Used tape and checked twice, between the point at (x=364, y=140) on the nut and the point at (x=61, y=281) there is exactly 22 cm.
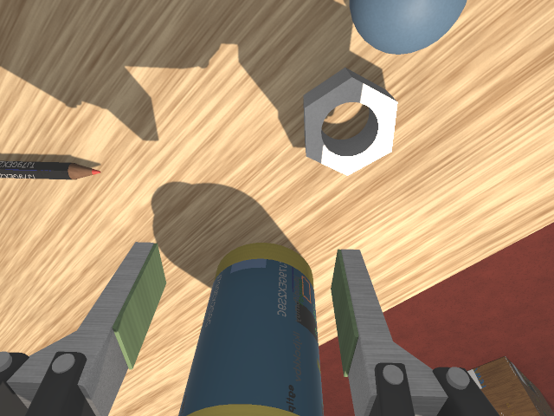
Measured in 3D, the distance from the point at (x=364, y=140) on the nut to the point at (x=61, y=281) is 22 cm.
